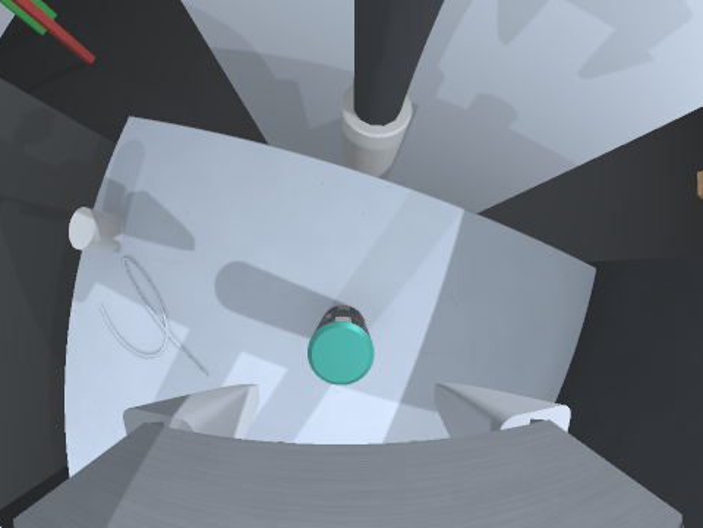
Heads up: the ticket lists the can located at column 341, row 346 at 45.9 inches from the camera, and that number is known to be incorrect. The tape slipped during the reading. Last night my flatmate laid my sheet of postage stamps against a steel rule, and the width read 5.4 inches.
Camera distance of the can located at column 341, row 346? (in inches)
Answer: Close to 9.5 inches.
